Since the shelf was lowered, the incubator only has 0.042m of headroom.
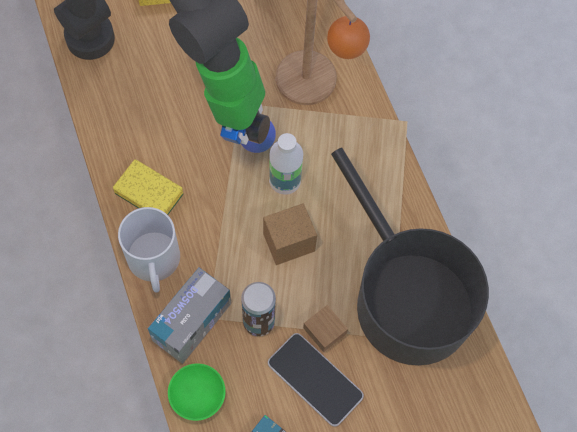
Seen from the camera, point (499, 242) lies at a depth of 2.4m.
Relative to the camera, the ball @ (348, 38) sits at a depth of 1.5m.
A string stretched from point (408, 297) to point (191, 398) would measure 0.4m.
